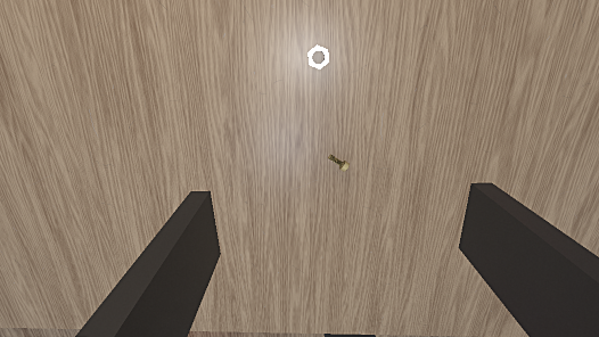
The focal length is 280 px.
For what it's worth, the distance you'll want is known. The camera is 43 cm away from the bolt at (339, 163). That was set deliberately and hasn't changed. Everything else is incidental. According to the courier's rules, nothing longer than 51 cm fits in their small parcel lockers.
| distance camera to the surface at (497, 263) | 10 cm |
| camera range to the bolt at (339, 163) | 43 cm |
